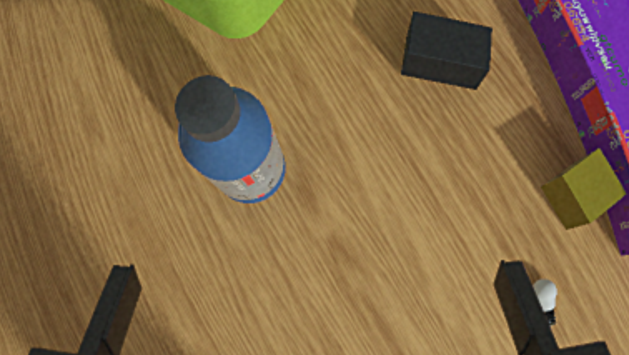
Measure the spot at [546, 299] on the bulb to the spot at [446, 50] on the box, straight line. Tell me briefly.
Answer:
About 0.188 metres, straight-line.
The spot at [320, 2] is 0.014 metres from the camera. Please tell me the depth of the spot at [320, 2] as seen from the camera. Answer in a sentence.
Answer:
That 0.014 metres doesn't fit this picture. I'd estimate 0.376 metres.
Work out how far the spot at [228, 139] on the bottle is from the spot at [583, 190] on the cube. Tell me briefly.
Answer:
0.236 metres or so.
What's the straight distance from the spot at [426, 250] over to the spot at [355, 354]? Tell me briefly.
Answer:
About 0.087 metres.
